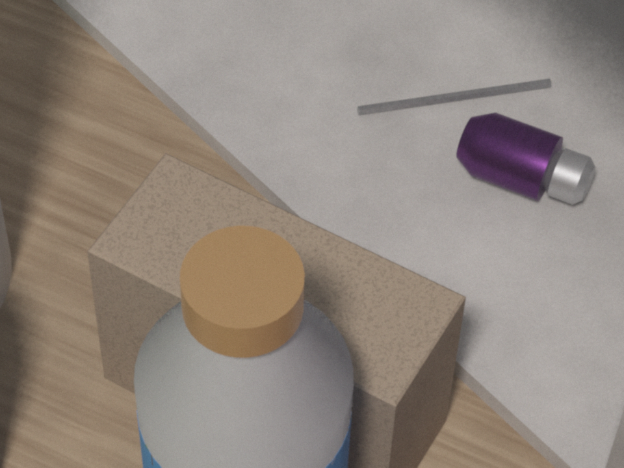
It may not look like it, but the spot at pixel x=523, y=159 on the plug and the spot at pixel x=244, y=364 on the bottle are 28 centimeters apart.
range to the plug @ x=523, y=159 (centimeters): 86.9
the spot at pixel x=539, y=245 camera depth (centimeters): 87.6
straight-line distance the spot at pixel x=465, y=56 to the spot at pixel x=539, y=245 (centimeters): 12.1
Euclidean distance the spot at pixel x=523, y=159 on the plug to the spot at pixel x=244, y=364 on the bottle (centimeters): 28
